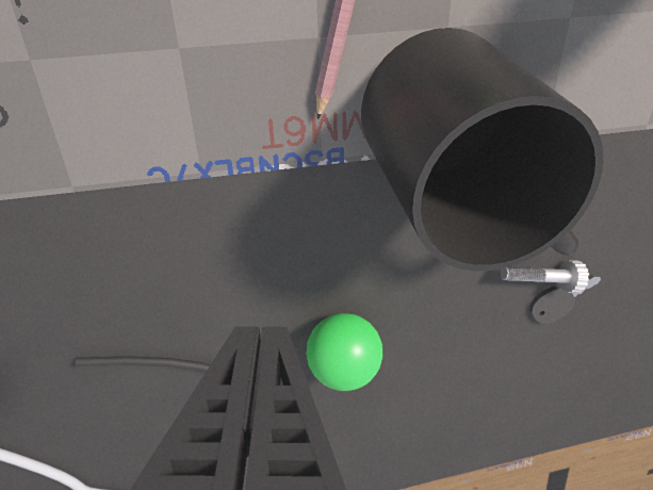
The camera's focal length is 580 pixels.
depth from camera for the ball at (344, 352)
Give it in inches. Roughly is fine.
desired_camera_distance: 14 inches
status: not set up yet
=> 12 inches
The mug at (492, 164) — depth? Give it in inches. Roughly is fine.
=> 11 inches
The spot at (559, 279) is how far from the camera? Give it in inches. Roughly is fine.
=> 13 inches
